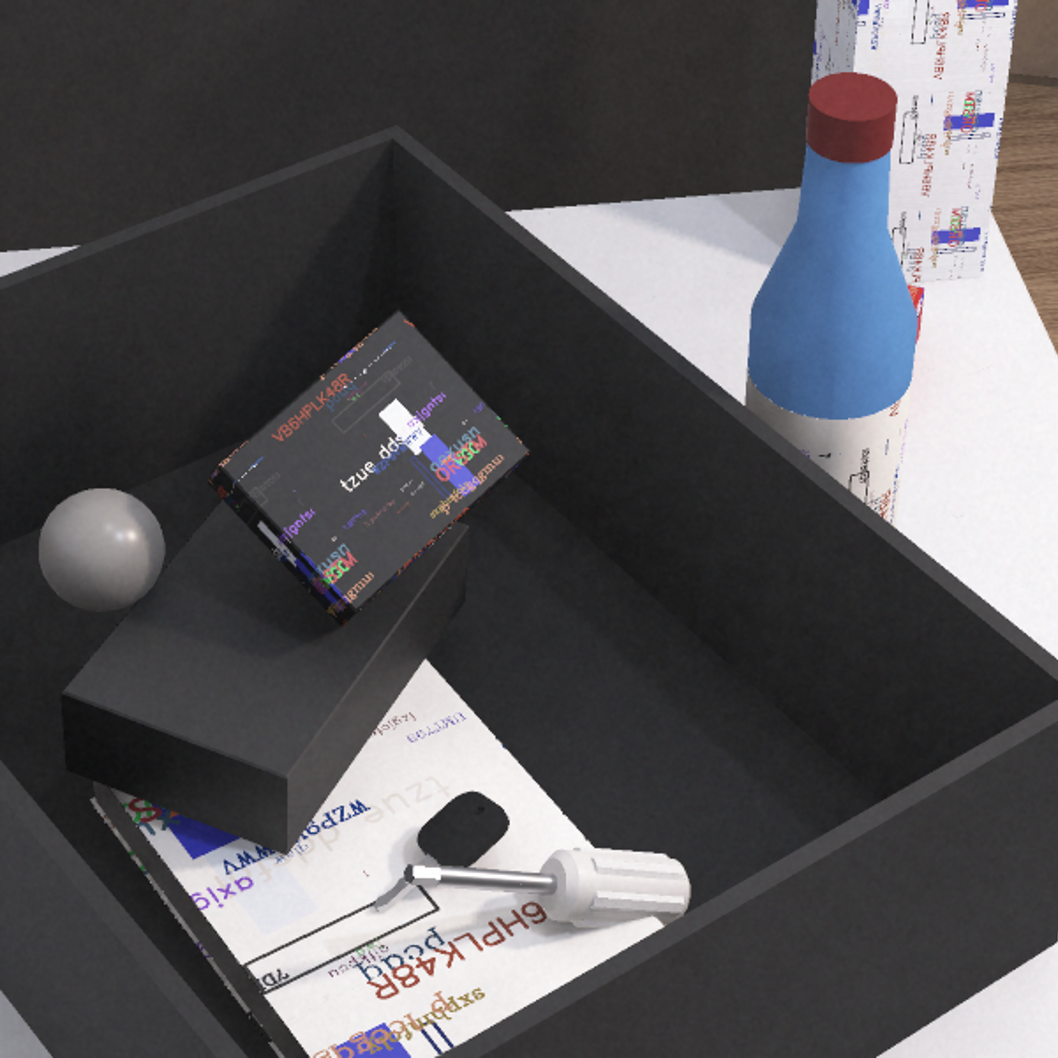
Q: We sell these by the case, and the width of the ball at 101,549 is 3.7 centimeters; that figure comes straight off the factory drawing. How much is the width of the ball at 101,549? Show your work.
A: True size ~ 3.7 cm (given)
There's nothing to calculate: the width is 3.7 cm.
